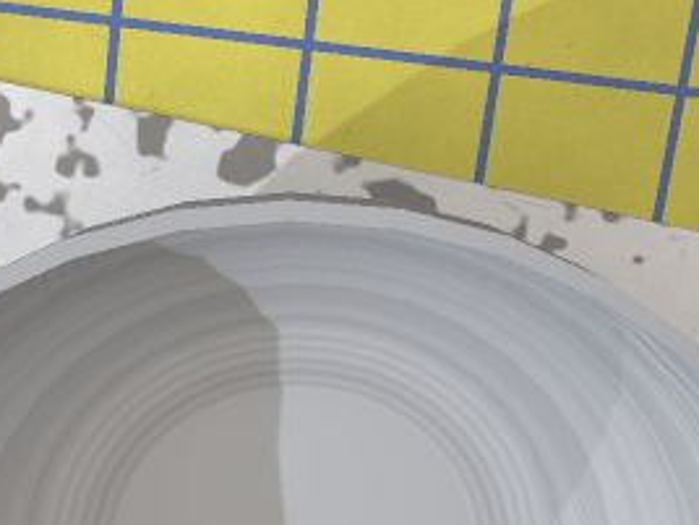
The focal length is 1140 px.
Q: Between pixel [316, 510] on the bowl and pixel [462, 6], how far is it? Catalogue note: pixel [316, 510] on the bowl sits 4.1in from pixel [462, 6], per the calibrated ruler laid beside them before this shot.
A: 4.1in
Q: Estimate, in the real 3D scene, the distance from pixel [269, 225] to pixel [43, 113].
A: It comes to 2.2in.
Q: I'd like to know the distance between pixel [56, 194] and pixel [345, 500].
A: 3.3in
